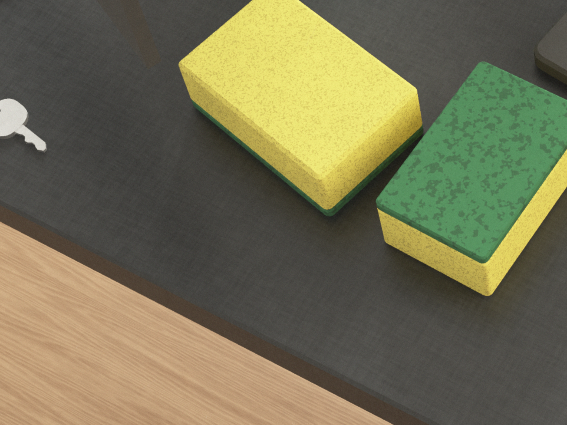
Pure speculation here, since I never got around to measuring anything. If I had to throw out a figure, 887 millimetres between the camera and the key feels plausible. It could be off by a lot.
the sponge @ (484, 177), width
Approximately 73 millimetres.
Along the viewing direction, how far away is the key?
Approximately 909 millimetres.
